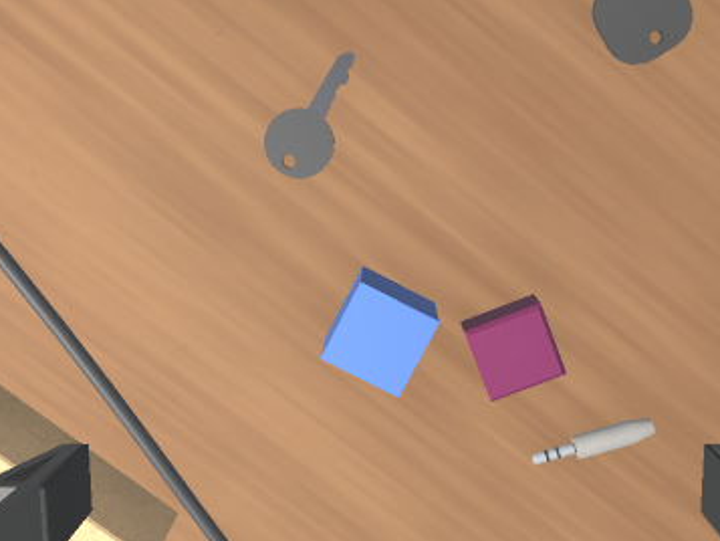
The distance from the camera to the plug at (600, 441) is 27.5 cm.
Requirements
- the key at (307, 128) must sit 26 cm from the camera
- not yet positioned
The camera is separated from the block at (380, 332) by 25.1 cm.
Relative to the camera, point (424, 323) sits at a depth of 25 cm.
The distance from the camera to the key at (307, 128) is 26.3 cm.
